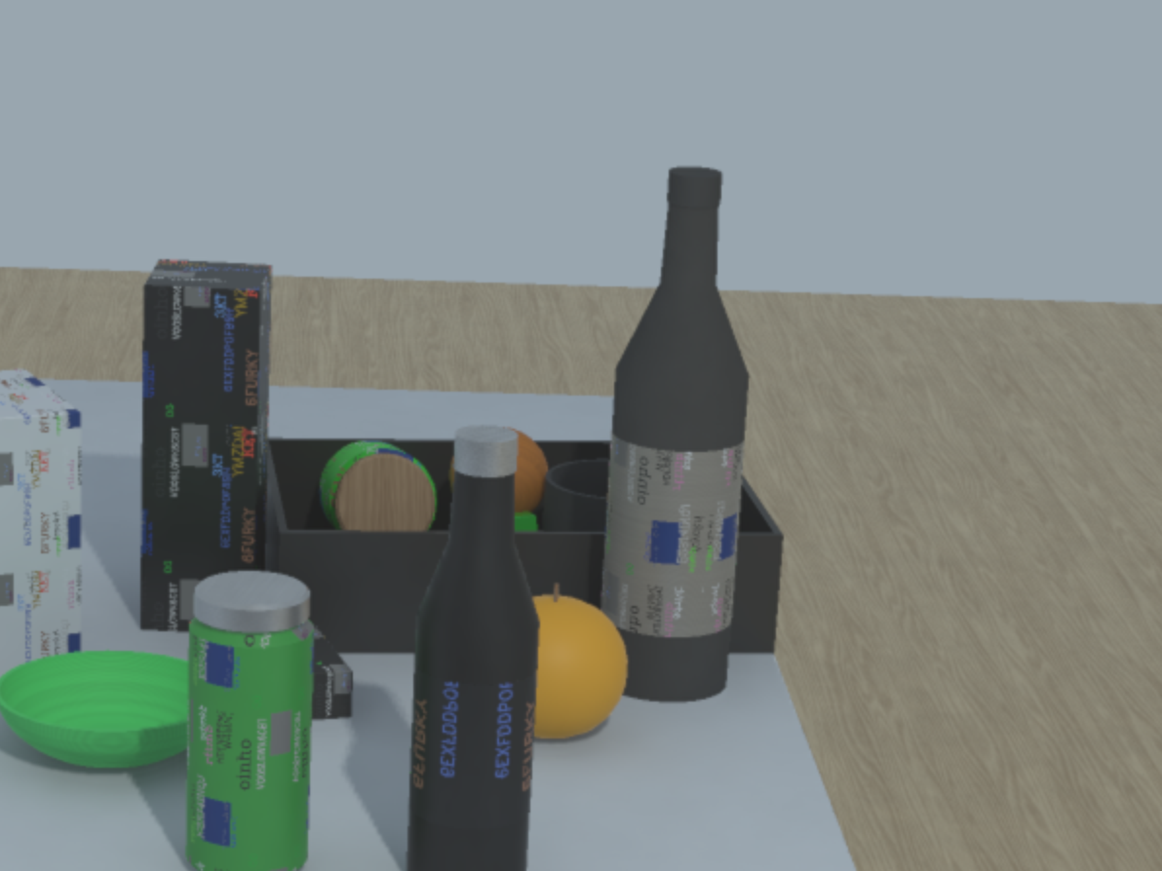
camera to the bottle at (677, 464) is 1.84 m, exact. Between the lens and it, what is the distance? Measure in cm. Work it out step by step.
Distance from the camera = 184.0 cm (your figure)
Answer: 184.0 cm
